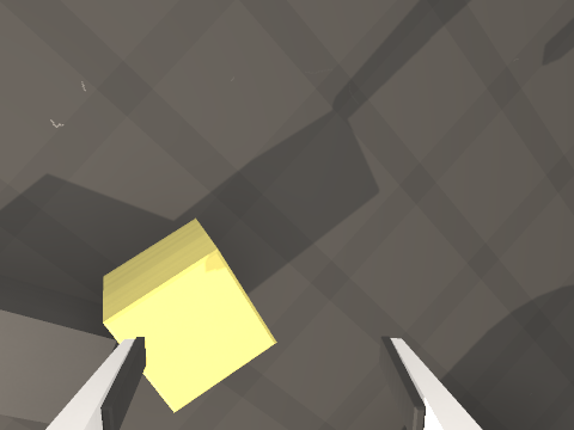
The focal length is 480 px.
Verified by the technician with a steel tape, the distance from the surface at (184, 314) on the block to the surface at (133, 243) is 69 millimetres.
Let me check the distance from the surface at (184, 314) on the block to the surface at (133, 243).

69 millimetres

